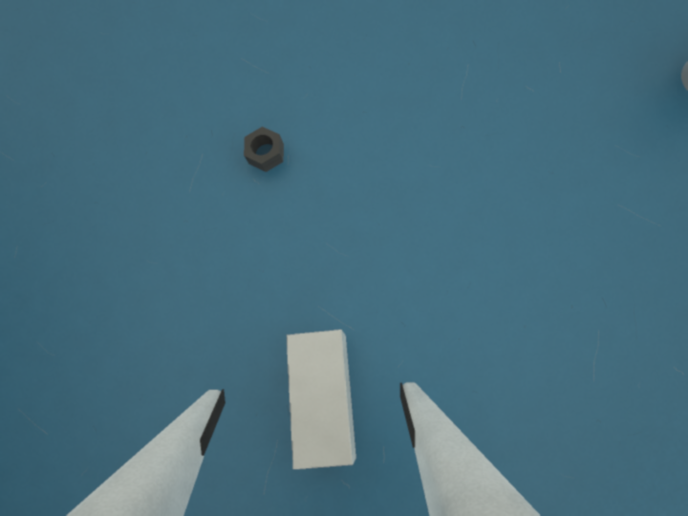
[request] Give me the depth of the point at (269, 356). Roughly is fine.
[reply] 23 centimetres, roughly.
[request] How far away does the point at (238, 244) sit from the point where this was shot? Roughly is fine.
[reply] Looks like 25 centimetres.
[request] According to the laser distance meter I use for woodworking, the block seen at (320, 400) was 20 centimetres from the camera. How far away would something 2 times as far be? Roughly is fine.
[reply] Going by the figure you gave, it's 40 centimetres.
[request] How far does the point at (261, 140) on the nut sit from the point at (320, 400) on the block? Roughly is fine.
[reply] I get 14 centimetres.
